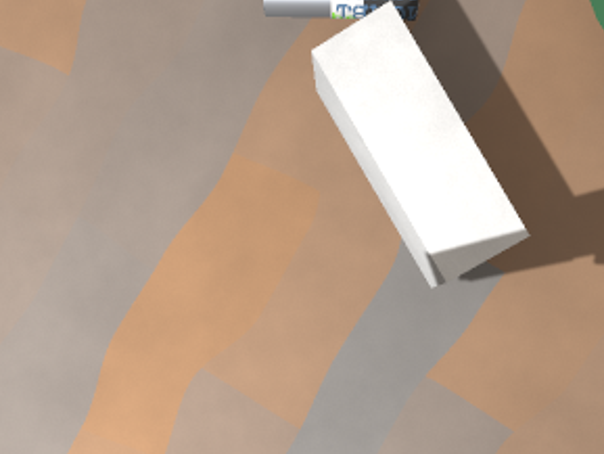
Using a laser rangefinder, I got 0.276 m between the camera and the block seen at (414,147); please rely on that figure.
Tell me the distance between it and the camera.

It's 0.276 m away.

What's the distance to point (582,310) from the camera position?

That's 0.308 m.

